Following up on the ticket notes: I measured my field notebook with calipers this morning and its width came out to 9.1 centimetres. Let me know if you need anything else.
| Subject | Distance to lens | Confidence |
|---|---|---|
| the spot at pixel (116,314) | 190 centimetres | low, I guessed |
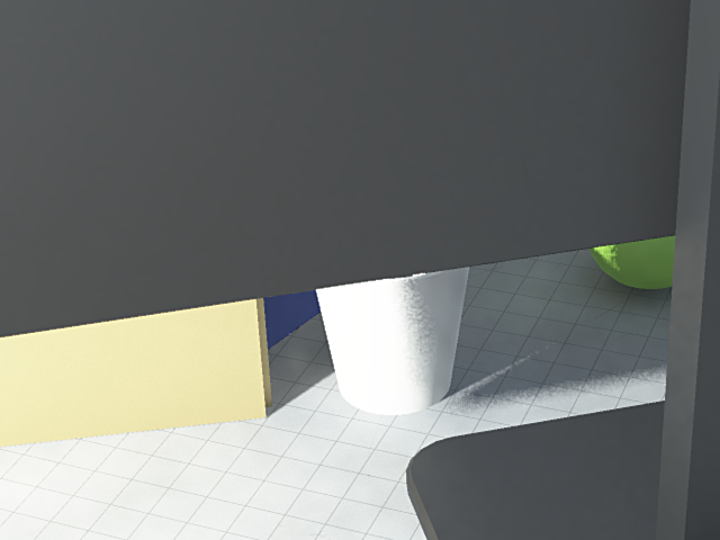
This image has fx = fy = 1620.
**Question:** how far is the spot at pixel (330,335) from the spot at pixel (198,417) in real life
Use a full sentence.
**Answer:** The distance from the spot at pixel (198,417) to the spot at pixel (330,335) is 7 centimetres.

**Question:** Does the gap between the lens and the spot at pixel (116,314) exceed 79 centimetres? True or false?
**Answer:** False.

